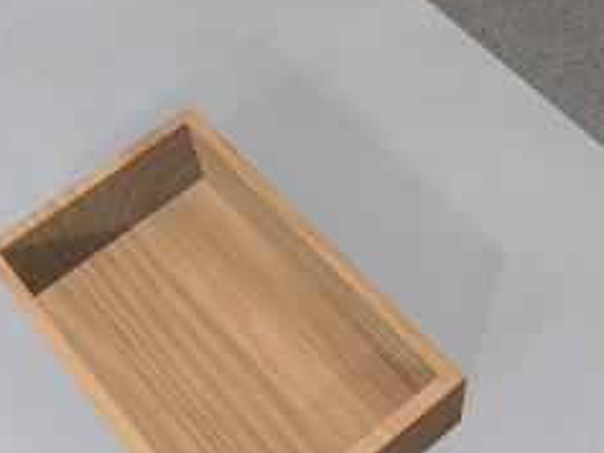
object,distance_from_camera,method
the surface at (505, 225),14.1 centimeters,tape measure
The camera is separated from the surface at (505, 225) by 14.1 centimeters.
